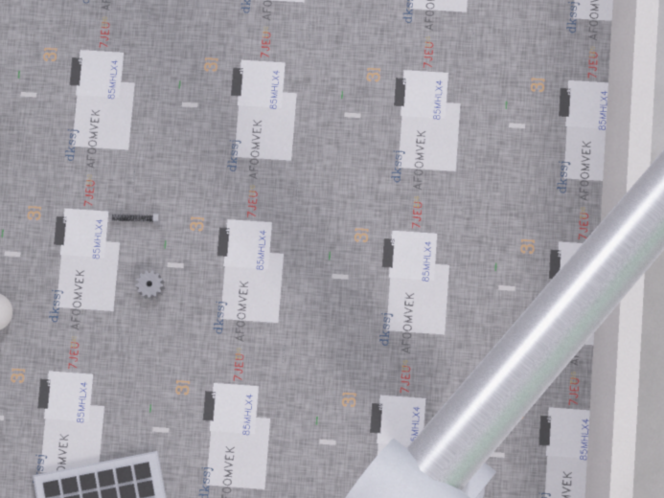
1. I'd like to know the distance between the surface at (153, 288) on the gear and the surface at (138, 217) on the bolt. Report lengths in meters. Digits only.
0.08
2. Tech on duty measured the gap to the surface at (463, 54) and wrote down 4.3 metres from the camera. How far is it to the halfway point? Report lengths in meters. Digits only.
2.15
